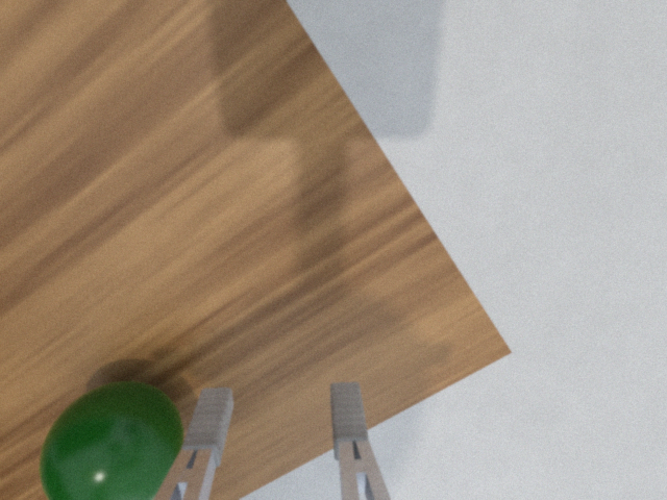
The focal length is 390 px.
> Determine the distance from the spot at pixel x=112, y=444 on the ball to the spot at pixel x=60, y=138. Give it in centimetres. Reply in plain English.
Straight line: 9.2 centimetres.
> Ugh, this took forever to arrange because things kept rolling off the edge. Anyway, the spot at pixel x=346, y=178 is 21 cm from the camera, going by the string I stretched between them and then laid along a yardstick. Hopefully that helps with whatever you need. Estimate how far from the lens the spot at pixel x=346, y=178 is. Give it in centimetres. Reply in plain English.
21 centimetres from the camera.
